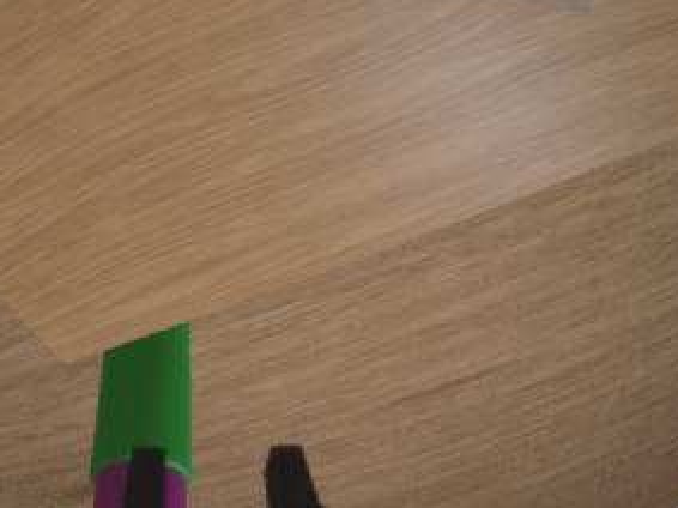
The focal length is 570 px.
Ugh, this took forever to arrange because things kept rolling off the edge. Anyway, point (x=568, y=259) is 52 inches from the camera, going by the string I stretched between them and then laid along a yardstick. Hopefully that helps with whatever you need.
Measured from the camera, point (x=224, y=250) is 11.3 inches away.
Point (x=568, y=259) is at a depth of 52 inches.
